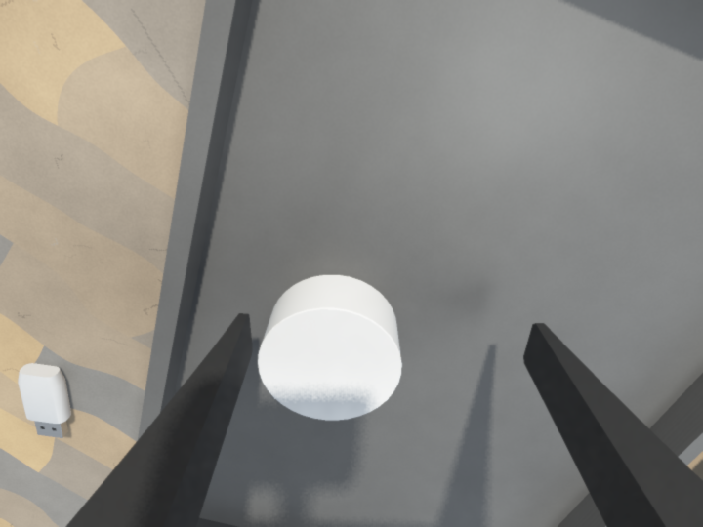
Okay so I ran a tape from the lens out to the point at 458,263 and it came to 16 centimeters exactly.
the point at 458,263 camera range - 16 centimeters
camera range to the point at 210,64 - 12 centimeters
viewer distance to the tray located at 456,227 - 15 centimeters
